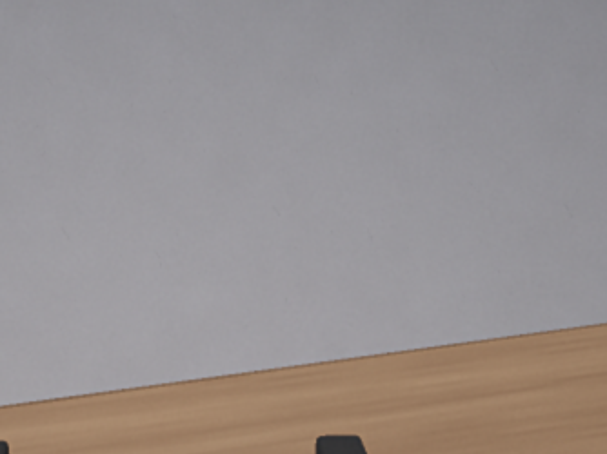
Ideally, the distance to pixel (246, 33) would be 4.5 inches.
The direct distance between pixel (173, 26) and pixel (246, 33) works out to 4.7 inches.
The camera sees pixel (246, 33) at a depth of 53.4 inches.
